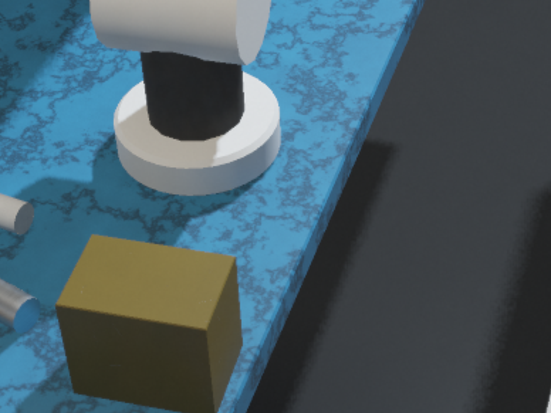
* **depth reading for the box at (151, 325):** 0.839 meters
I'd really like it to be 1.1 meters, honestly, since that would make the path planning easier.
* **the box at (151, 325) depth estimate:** 0.839 meters
